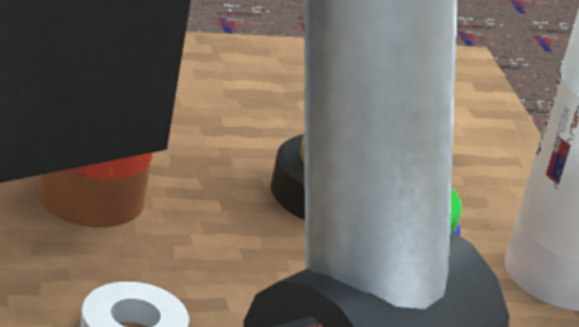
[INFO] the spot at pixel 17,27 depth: 988 mm
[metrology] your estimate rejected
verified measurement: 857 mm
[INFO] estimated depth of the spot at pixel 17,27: 857 mm
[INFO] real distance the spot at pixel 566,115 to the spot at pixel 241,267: 207 mm
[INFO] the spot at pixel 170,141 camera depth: 1105 mm
